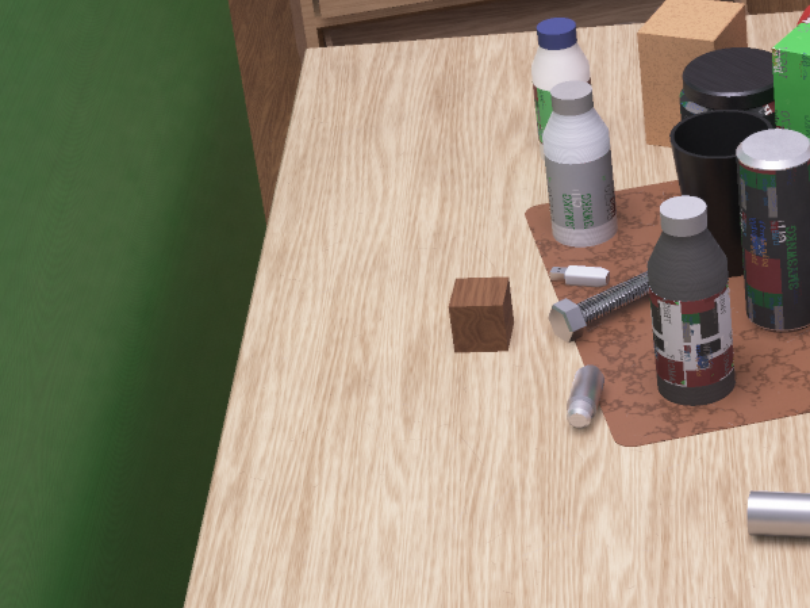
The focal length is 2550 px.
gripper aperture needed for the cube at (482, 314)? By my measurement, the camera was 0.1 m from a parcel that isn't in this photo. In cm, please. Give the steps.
Distance from the camera: about 174.0 cm
Edges: (450, 315), (513, 313)
Apparent span = sqrt((513 - 450)^2 + (315 - 313)^2) = 63 px
Physical span = distance from the camera * apparent span / focal length = 174.0 * 63 / 2550 = 4.3 cm
